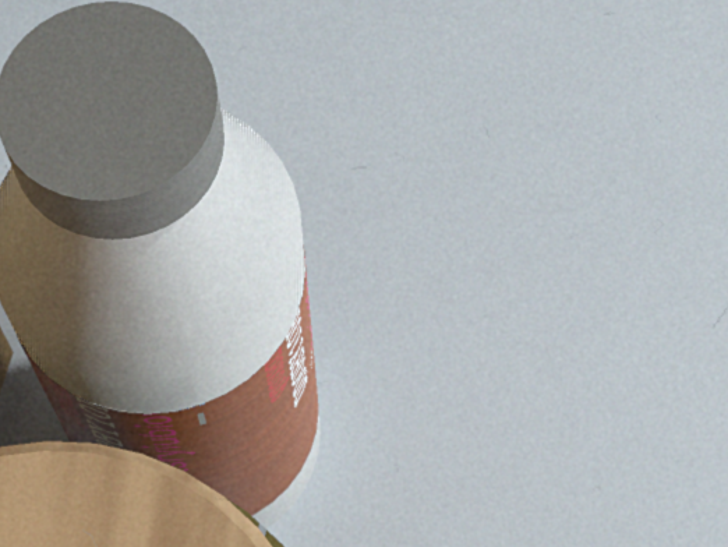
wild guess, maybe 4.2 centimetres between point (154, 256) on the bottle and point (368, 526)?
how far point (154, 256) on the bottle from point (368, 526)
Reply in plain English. A string stretched from point (154, 256) on the bottle to point (368, 526) would measure 13.2 centimetres.
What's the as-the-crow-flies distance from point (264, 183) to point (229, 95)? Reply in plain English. The direct distance between point (264, 183) and point (229, 95) works out to 14 centimetres.
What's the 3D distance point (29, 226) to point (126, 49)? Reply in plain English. The straight-line distance between point (29, 226) and point (126, 49) is 3.3 centimetres.
